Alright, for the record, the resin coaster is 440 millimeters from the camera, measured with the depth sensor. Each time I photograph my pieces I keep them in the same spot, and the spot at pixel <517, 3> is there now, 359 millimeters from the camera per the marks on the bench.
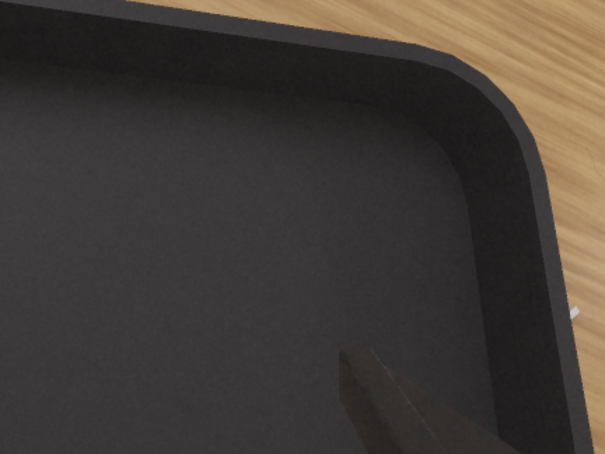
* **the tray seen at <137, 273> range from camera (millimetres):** 238
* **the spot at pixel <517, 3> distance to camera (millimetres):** 359
